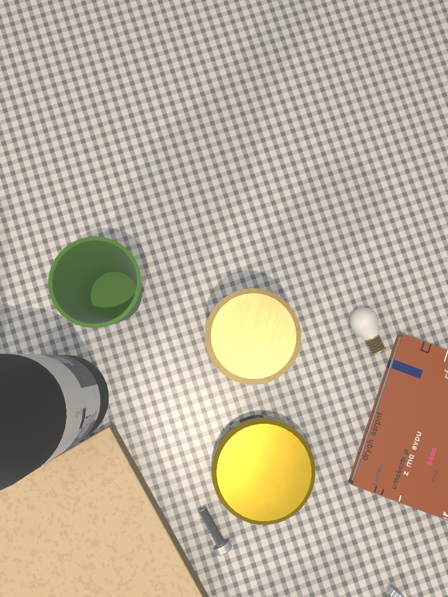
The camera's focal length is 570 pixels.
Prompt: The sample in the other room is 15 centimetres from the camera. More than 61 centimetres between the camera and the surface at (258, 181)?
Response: no

